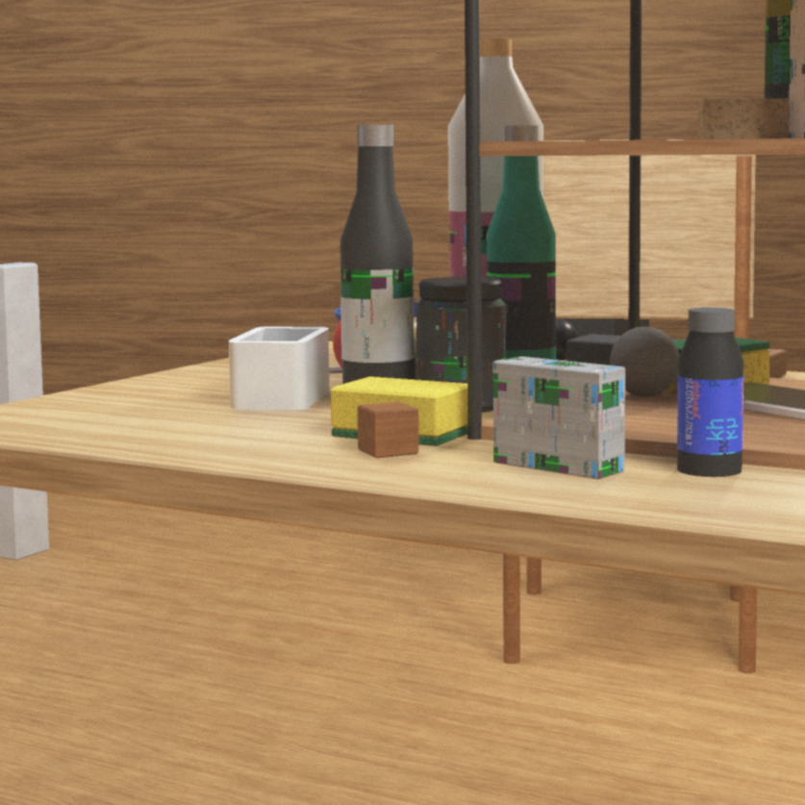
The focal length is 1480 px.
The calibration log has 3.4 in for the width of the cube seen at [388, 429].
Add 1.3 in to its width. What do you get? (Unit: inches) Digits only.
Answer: 4.7
